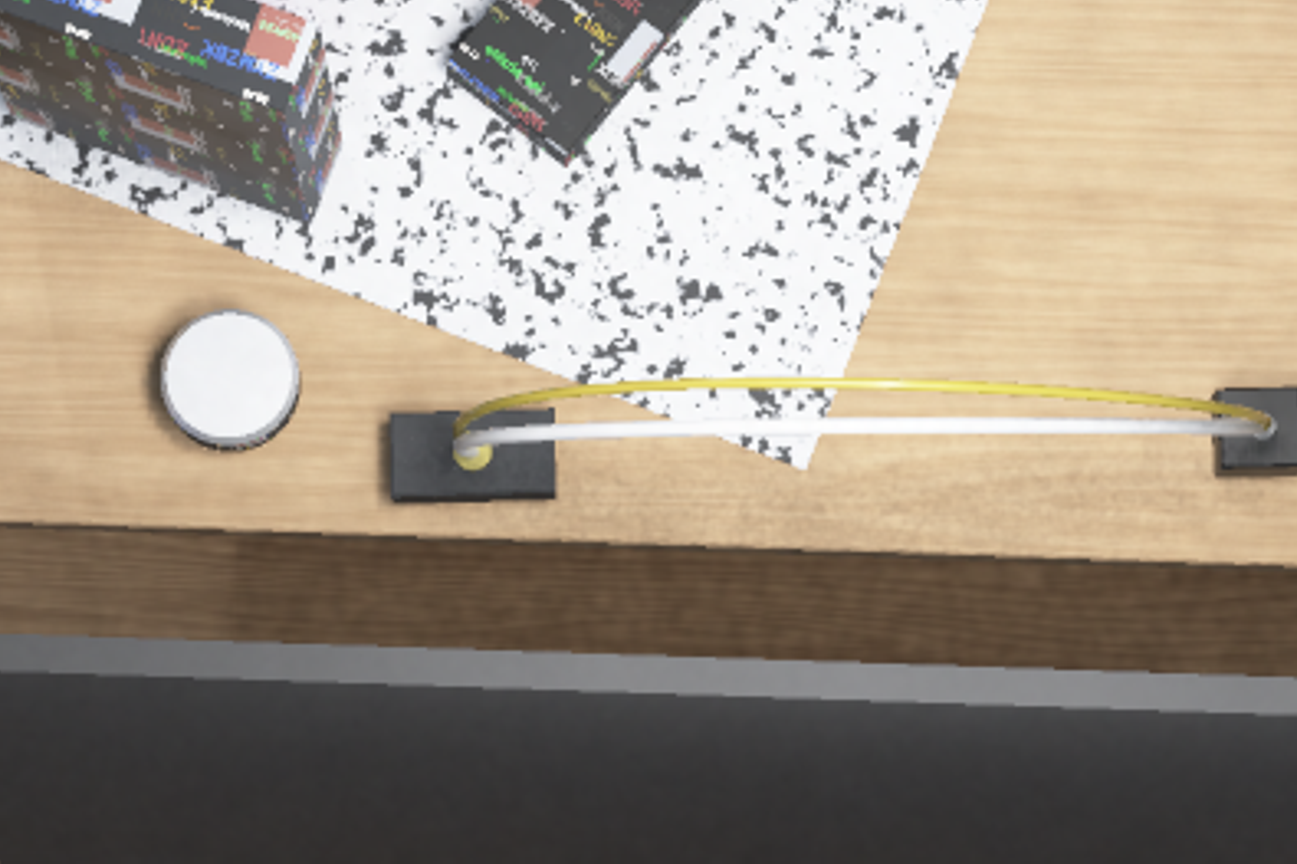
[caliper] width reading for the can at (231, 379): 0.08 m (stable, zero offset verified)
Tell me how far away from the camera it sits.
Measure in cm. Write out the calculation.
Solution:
True span = 8.0 cm, as given
Endpoints: (165, 402), (293, 359)
Span in pixels = √((293 − 165)² + (402 − 359)²) = 135 px
Focal length ≈ 5530 px
Depth = focal length × true span ÷ span in pixels = 5530 × 8.0 ÷ 135 = 327.7 cm
